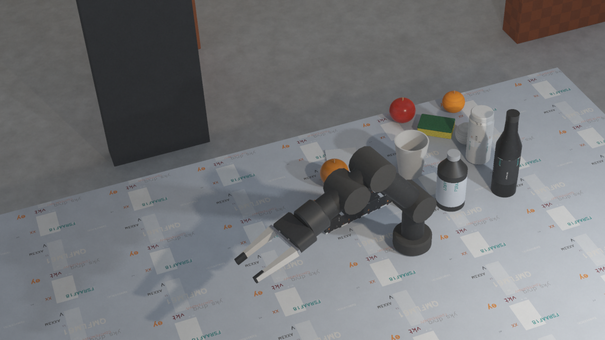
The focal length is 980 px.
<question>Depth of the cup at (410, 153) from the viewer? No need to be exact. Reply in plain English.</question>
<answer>The camera is separated from the cup at (410, 153) by 233 cm.</answer>
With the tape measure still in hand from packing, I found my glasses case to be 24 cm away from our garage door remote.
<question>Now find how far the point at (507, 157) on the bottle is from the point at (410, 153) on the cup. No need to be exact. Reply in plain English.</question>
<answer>In the real scene, the point at (410, 153) on the cup and the point at (507, 157) on the bottle are separated by 23 cm, point to point.</answer>
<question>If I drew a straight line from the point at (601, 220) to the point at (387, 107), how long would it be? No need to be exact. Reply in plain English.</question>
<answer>Measured in 3D, the distance from the point at (601, 220) to the point at (387, 107) is 168 cm.</answer>
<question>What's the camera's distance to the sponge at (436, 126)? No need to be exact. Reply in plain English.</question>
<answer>Seen from the camera, the sponge at (436, 126) lies at a depth of 251 cm.</answer>
